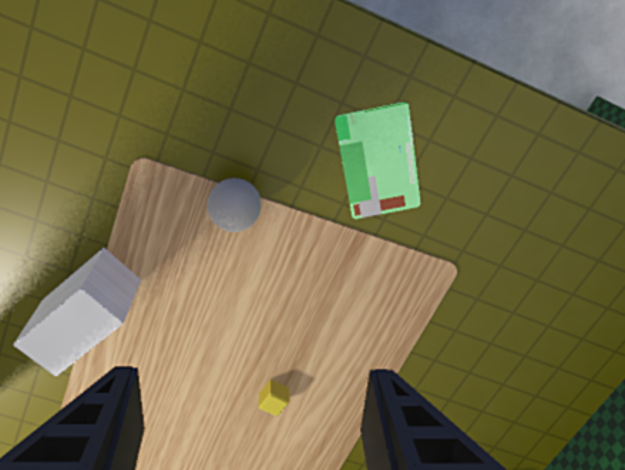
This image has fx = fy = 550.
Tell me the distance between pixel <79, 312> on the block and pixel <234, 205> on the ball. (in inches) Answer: about 5 inches
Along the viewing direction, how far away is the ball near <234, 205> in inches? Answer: about 15 inches
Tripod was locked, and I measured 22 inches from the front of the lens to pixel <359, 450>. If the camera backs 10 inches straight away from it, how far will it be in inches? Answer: 32 inches
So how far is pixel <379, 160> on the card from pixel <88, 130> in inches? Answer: about 8 inches
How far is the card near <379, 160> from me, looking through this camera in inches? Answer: about 16 inches
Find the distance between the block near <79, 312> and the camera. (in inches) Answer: about 15 inches
